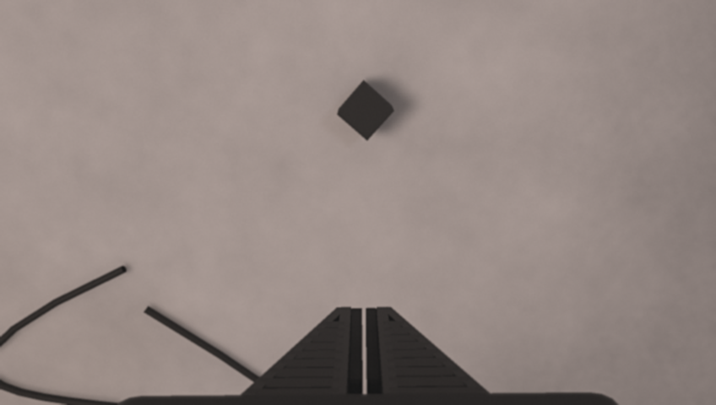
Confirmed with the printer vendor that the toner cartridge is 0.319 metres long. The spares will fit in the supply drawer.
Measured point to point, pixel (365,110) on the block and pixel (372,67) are 0.034 metres apart.
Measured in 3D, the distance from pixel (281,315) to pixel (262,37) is 0.191 metres.
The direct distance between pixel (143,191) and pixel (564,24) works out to 0.289 metres.
